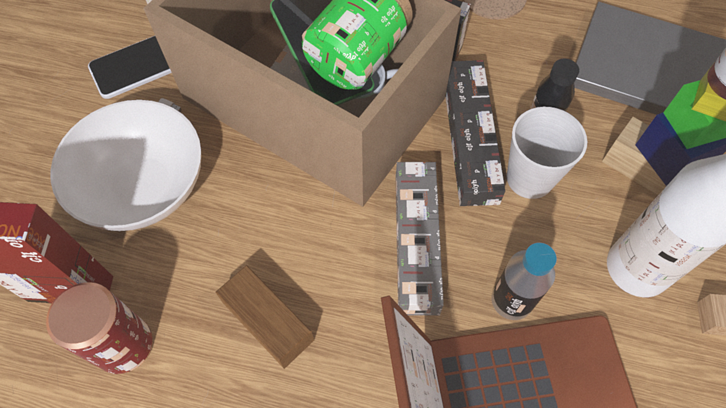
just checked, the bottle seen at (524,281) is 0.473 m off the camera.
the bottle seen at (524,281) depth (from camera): 0.473 m
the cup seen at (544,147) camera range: 0.593 m
